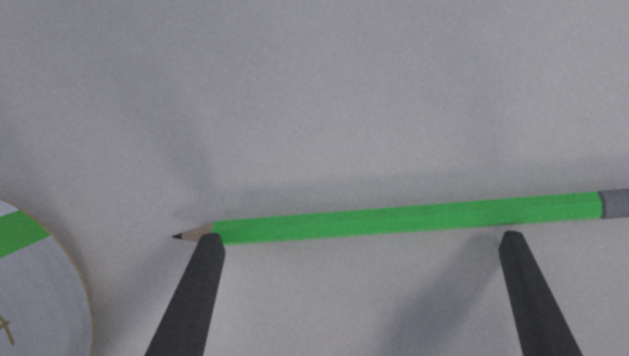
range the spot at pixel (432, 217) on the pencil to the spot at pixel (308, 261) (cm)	4
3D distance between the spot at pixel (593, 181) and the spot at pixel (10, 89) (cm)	16
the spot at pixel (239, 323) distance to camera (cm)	14
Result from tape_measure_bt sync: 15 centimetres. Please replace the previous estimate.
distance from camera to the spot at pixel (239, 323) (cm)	15
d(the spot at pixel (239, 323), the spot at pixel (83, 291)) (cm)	5
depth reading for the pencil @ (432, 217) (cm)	12
